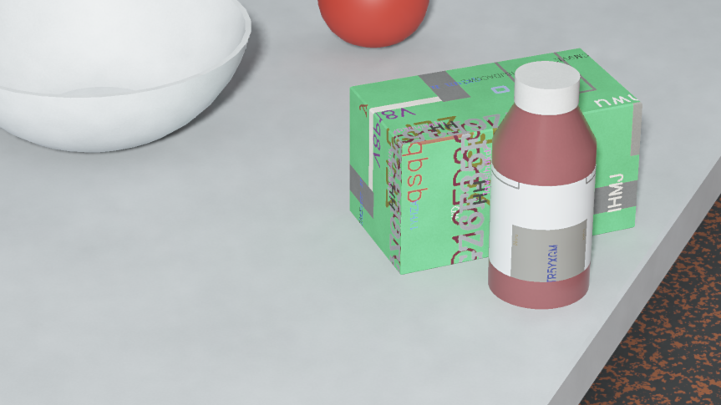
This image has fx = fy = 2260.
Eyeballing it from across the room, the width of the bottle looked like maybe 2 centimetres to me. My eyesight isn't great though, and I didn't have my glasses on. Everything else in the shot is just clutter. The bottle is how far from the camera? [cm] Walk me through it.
True size ≈ 4.8 cm
Edge pixels: (490, 183), (594, 187)
Apparent size = sqrt((594 - 490)^2 + (187 - 183)^2) = 104 px
Depth = focal length * true size / apparent size = 2260 * 4.8 / 104 = 104.3 cm
